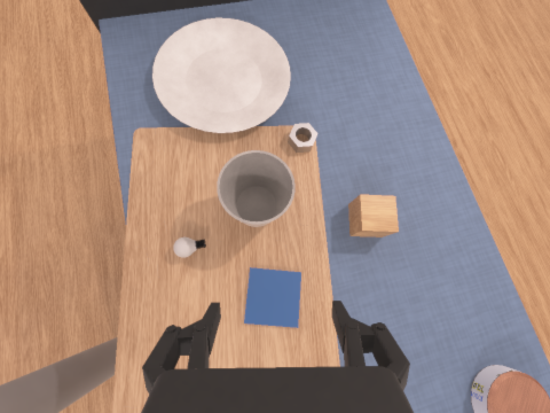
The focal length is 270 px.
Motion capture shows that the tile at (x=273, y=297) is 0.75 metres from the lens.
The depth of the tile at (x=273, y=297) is 0.75 metres.
